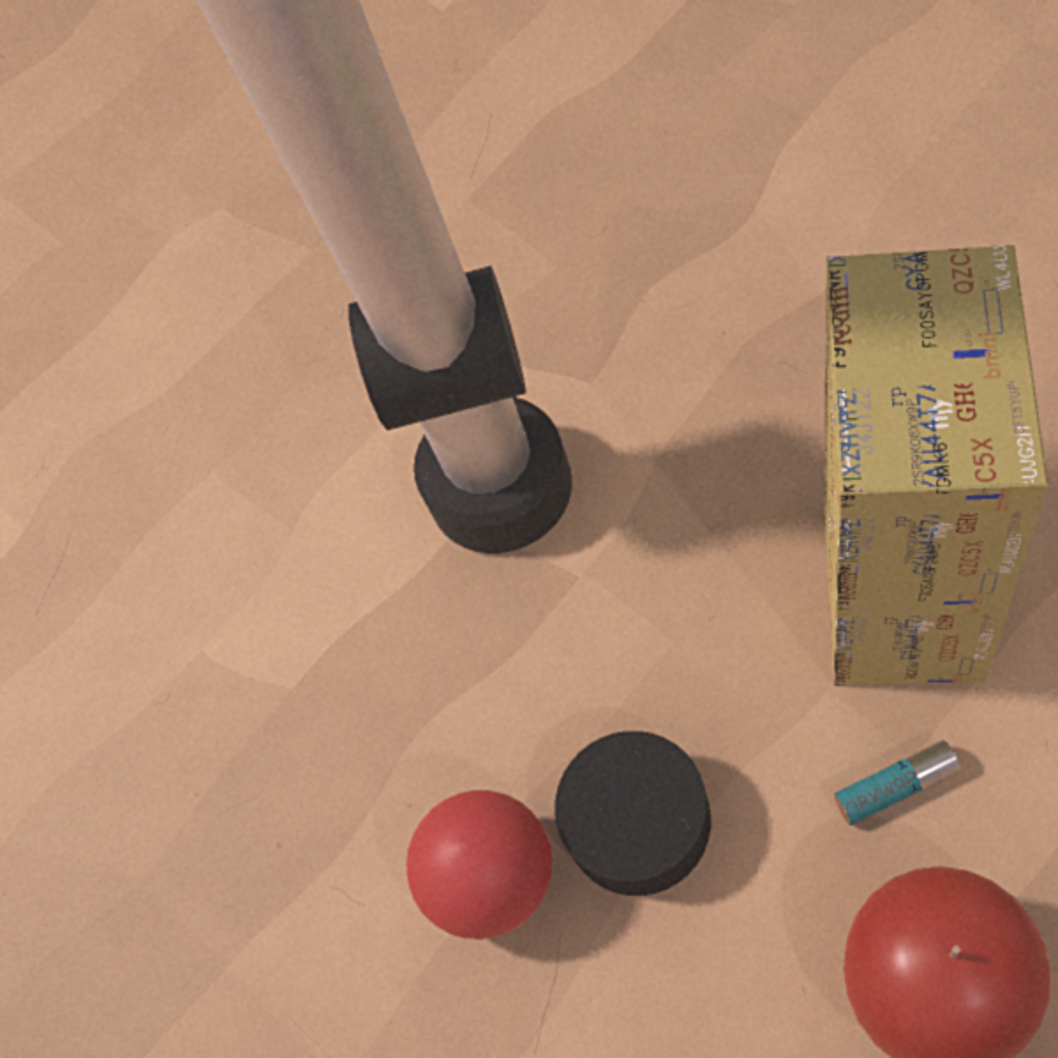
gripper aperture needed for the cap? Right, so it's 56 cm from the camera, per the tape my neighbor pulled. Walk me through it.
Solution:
Distance from the camera: about 56.0 cm (from the question)
Edges: (560, 837), (704, 789)
Size in pixels = sqrt((704 - 560)^2 + (837 - 789)^2) = 152 px
Focal length: about 1360 px
Physical size = distance from the camera * size in pixels / focal length = 56.0 * 152 / 1360 = 6.3 cm
